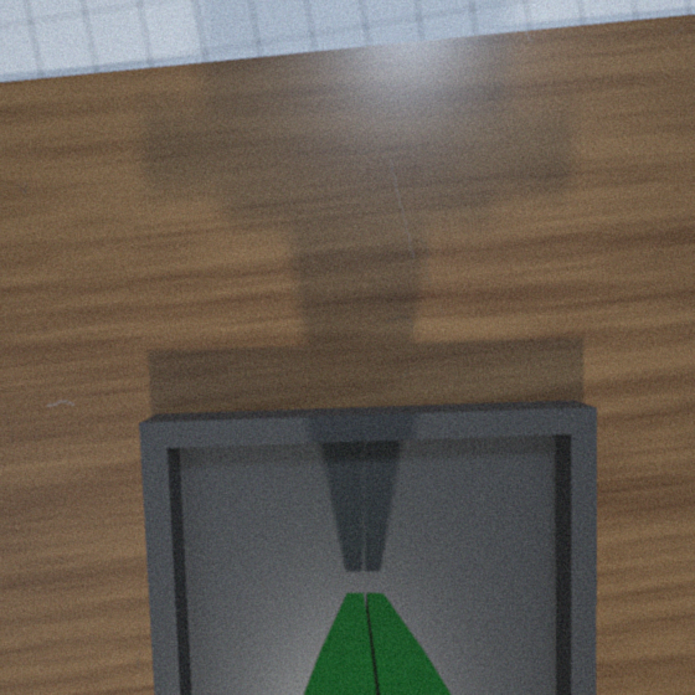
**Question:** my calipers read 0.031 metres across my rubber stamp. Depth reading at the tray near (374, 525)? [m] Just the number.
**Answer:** 0.151

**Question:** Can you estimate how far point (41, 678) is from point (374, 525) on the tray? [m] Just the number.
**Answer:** 0.122

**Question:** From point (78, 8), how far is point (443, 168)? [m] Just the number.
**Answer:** 0.123

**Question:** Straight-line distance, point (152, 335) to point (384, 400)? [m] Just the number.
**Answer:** 0.077

